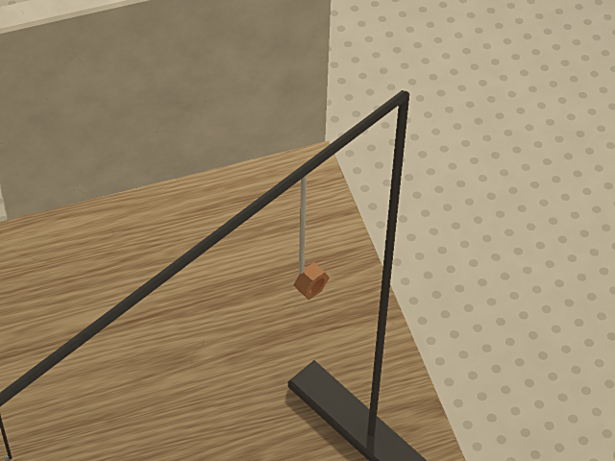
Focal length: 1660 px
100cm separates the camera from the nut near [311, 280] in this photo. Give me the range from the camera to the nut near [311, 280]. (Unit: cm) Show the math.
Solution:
Distance from the camera = 100.0 cm (given)
There's nothing to calculate: the depth is 100.0 cm.
